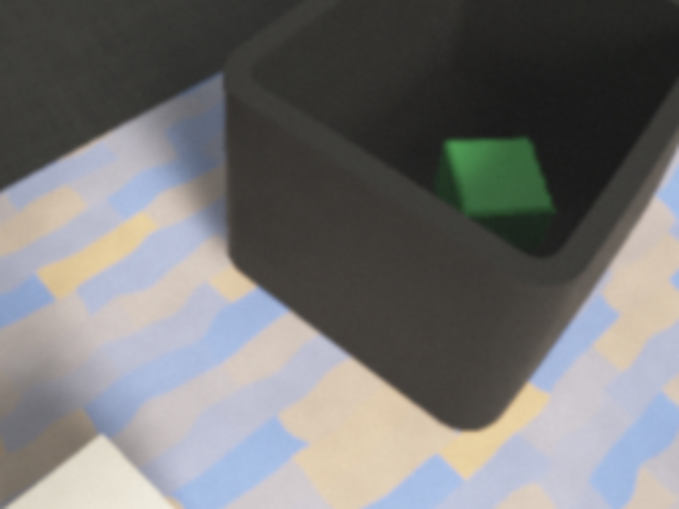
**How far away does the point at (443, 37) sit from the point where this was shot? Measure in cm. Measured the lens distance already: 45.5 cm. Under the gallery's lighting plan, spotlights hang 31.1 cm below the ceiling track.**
45.5 cm

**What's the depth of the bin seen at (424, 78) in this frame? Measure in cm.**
46.7 cm

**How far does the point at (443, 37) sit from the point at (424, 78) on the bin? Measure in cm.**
2.6 cm

